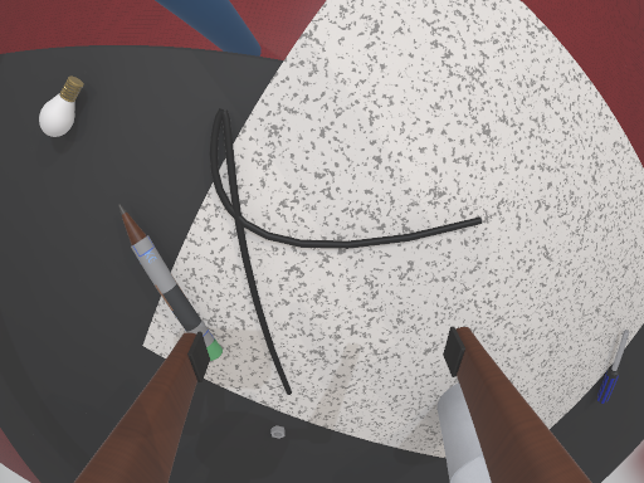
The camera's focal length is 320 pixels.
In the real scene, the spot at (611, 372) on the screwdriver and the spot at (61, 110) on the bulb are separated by 63.5 cm, point to point.
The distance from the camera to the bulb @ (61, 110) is 15.6 cm.
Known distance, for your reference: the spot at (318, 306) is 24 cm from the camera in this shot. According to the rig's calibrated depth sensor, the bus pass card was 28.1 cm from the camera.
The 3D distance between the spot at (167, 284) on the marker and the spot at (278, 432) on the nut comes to 19.1 cm.
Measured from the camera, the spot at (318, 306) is 24 cm away.
